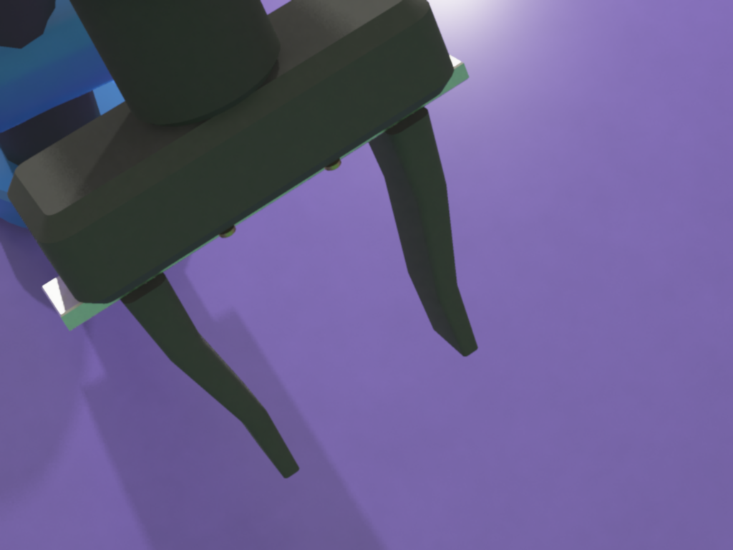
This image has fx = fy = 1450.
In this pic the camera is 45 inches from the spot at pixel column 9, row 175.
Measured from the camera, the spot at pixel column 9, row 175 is 45 inches away.
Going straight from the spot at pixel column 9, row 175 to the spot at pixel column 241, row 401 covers 26.7 inches.
